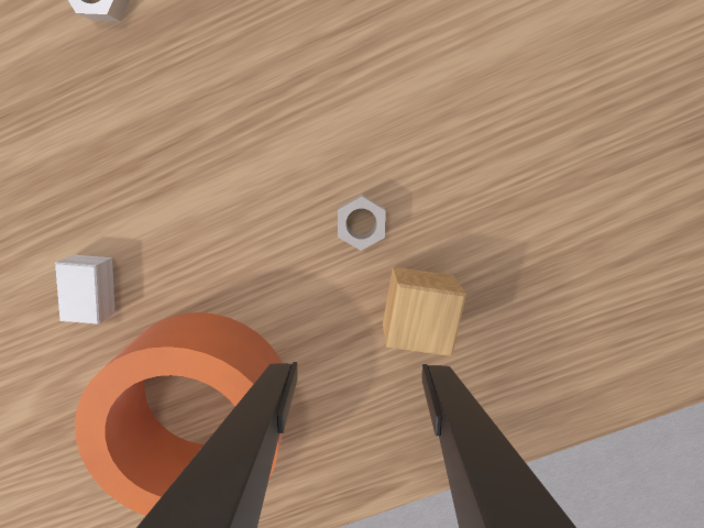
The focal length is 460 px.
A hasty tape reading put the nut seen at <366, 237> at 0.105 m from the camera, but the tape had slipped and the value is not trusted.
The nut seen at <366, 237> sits 0.254 m from the camera.
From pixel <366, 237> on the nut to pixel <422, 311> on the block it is 0.051 m.
